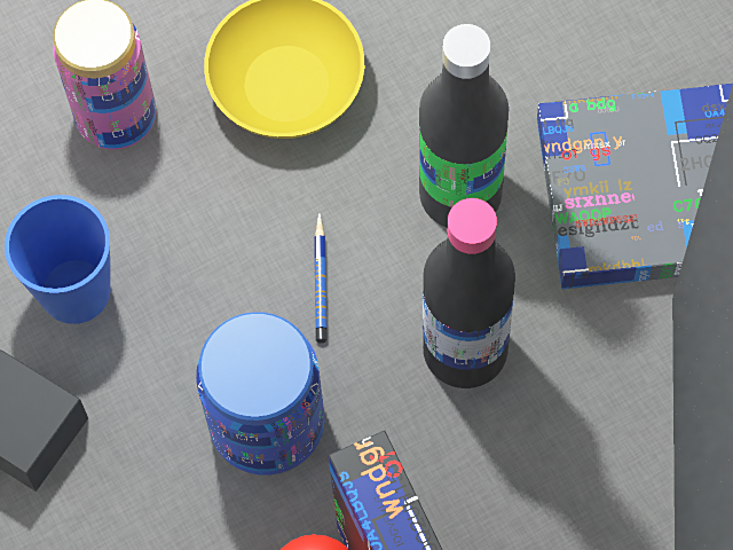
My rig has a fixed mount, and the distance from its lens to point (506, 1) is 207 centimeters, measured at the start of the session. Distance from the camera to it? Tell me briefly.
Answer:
According to the information above, 207 centimeters.
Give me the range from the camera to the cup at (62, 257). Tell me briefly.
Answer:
That's 197 centimeters.
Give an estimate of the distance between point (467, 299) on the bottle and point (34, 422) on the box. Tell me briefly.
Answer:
It comes to 38 centimeters.
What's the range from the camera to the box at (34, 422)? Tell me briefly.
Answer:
188 centimeters from the camera.
